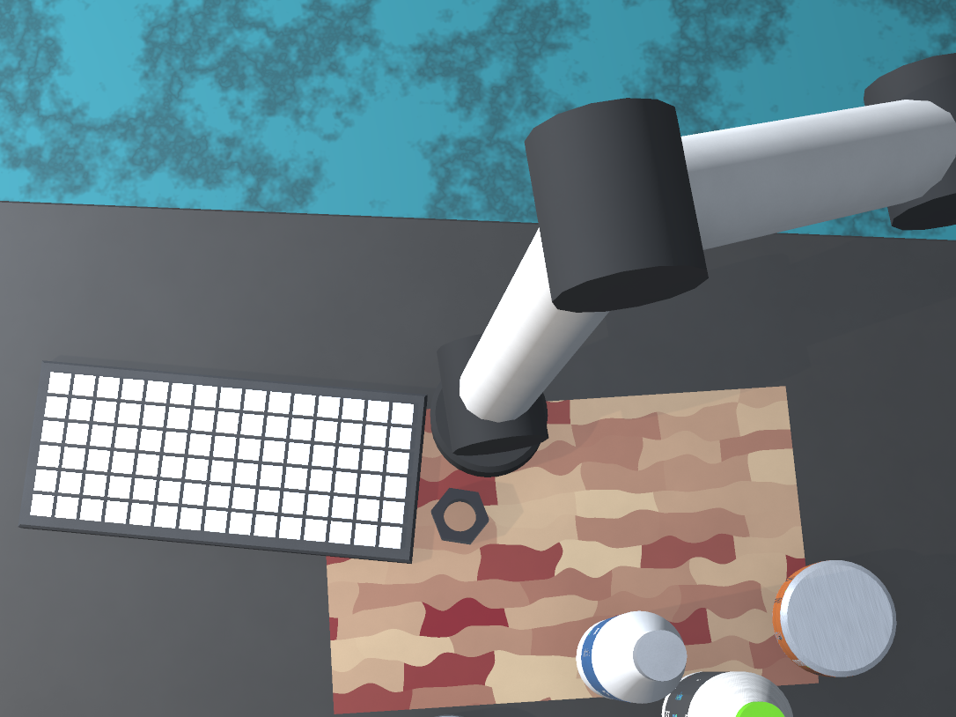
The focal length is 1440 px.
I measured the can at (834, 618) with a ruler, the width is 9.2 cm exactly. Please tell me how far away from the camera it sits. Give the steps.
True size = 9.2 cm (given)
Opposite edges: (772, 618), (895, 618)
Apparent size = 895 - 772 = 123 px
Depth = focal length · true size / apparent size = 1440 · 9.2 / 123 = 107.7 cm
